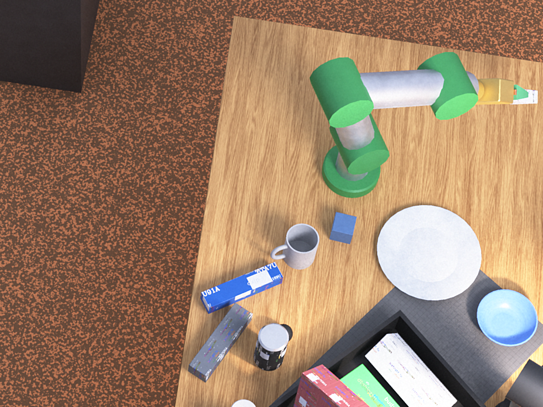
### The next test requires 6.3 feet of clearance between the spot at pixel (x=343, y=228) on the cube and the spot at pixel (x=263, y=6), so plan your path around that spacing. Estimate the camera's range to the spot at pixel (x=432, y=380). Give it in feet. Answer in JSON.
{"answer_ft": 12.1}

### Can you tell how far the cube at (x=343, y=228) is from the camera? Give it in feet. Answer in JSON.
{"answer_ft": 12.7}

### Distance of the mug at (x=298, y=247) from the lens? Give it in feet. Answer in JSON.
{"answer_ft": 12.7}

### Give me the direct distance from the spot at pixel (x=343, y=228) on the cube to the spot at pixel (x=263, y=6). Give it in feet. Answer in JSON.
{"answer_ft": 4.5}

